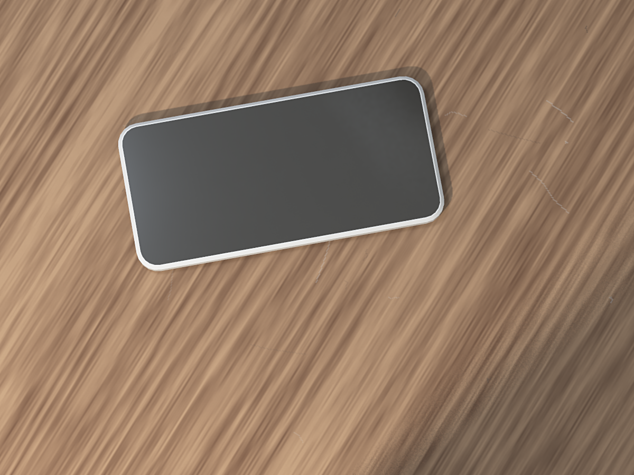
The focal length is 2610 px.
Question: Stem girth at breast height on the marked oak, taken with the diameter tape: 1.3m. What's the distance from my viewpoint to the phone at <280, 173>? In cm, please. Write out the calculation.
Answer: True span ≈ 7.2 cm
Opposite edges: (267, 99), (294, 246)
Span in pixels = sqrt((294 - 267)^2 + (246 - 99)^2) = 149 px
Distance = focal length * true span / span in pixels = 2610 * 7.2 / 149 = 126.1 cm
